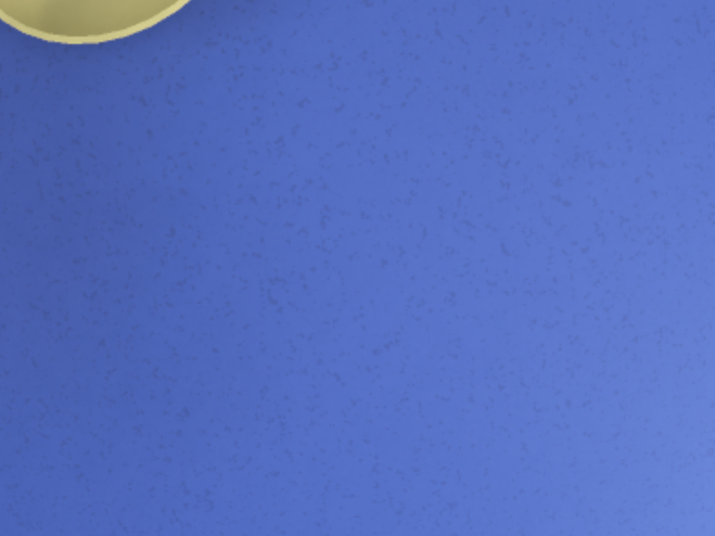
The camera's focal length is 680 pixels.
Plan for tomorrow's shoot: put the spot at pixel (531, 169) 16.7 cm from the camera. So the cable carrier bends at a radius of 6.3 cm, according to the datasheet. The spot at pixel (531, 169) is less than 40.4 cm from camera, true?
yep
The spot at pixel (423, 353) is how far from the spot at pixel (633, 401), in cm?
12 cm
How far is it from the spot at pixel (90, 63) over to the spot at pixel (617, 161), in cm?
25.1 cm
